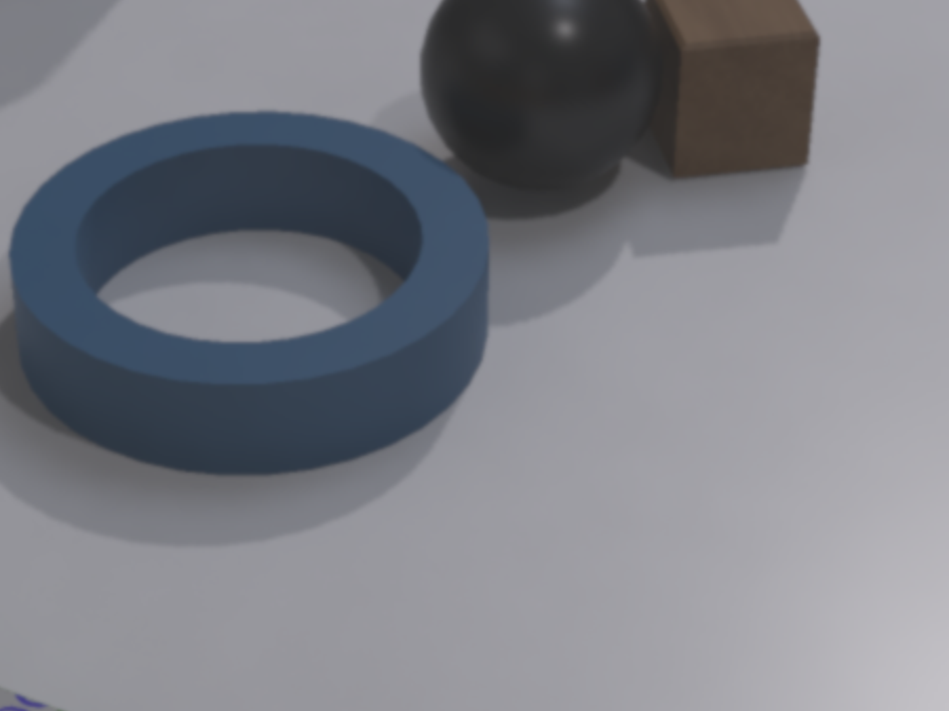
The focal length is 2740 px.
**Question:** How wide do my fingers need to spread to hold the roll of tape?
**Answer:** Close to 10.1 centimetres.

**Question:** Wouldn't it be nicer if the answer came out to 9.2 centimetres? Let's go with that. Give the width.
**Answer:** Around 10.1 centimetres, I'd say.

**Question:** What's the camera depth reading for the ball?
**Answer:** About 61.4 centimetres.

